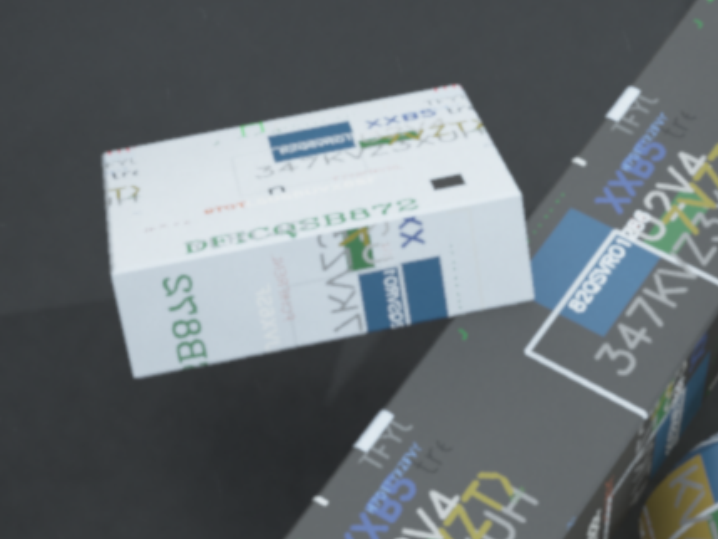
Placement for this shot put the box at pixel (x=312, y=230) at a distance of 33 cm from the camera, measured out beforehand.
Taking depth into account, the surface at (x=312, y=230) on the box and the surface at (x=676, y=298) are 6 cm apart.
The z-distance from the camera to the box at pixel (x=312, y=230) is 33 cm.
